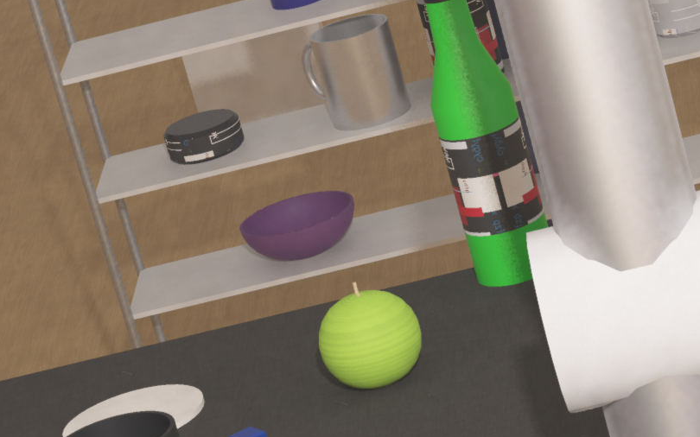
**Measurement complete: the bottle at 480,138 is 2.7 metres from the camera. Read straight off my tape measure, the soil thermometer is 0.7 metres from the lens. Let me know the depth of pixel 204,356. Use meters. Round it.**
2.8

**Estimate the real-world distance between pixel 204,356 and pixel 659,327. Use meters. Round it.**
0.7

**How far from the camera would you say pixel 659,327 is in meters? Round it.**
2.1

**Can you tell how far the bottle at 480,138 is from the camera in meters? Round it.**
2.7

